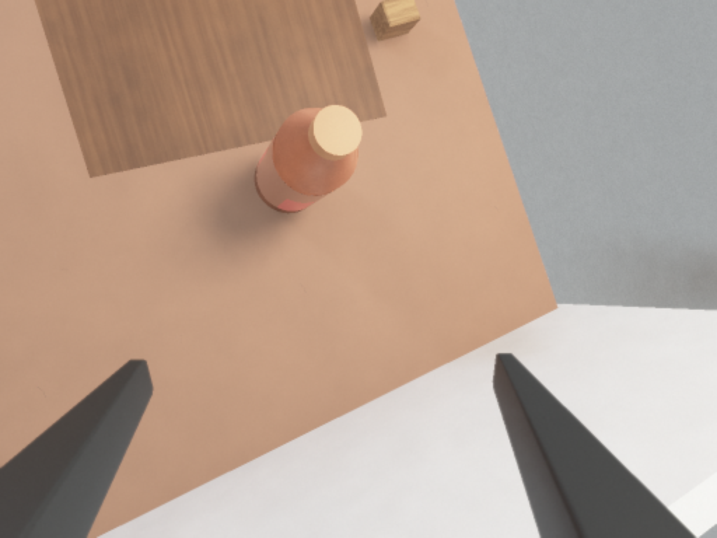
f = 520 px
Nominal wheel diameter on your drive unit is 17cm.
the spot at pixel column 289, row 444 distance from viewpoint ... 44cm
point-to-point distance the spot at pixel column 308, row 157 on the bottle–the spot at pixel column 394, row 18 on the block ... 21cm
